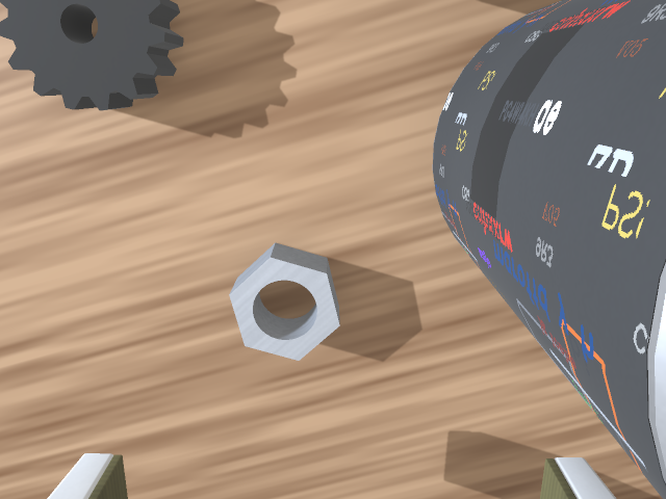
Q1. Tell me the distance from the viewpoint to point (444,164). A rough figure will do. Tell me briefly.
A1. Depth: 0.13 m.

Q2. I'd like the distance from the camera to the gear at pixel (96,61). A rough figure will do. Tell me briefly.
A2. 0.12 m from the camera.

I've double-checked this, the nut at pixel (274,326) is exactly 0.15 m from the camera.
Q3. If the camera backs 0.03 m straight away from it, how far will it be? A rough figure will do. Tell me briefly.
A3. That would be 0.18 m.

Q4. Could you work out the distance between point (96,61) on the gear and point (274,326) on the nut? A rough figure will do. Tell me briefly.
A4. I get 0.08 m.

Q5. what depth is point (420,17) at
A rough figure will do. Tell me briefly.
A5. The depth is 0.13 m.

